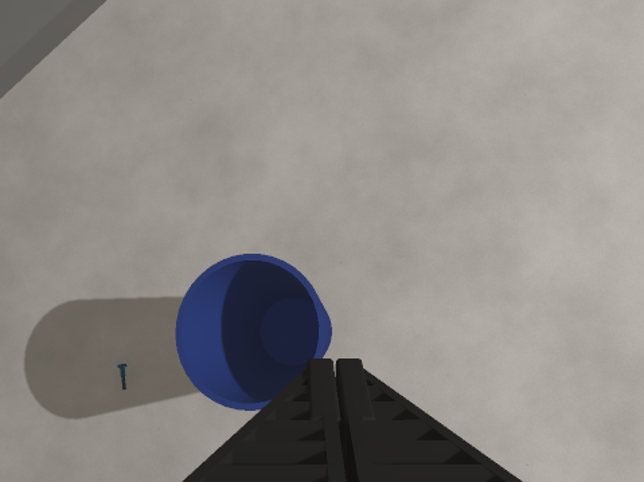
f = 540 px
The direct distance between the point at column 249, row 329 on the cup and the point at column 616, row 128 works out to 252 mm.
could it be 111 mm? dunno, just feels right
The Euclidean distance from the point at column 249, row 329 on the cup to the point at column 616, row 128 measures 252 mm.
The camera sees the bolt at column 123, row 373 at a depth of 345 mm.
